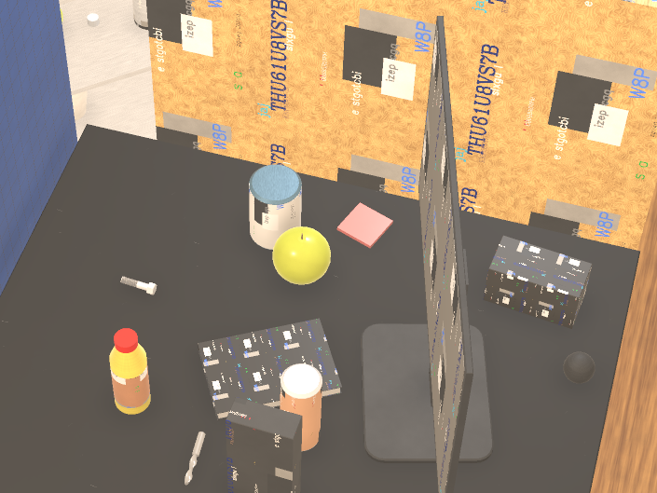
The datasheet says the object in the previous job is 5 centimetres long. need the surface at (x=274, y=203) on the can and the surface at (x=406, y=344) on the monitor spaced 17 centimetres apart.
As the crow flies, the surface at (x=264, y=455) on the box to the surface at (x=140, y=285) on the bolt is 41 centimetres.
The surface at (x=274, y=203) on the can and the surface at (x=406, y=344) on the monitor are 27 centimetres apart.
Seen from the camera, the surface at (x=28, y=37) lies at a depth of 229 centimetres.
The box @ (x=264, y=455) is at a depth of 204 centimetres.
